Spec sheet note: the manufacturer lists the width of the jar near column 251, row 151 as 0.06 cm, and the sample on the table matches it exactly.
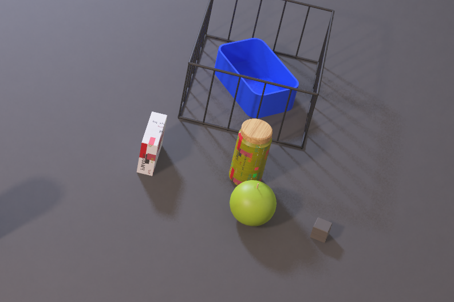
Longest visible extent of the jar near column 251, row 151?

It measures roughly 0.12 m.

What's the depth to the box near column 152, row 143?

Depth: 2.15 m.

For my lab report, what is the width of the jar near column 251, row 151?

It looks closer to 0.06 m, so I'd double-check that 0.06 cm.

